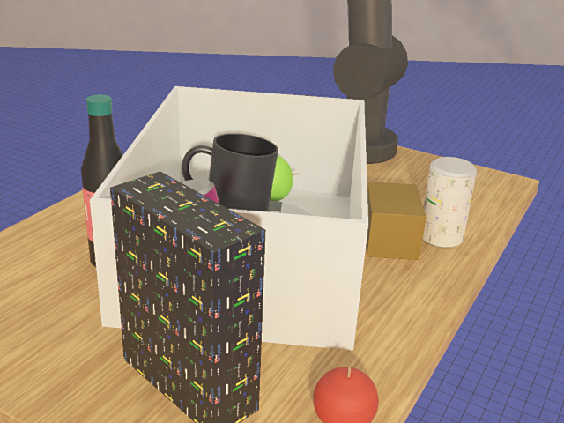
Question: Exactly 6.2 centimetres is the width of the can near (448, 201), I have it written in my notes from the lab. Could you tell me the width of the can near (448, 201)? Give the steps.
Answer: True size ~ 6.2 cm (as stated)
Answer: 6.2 cm
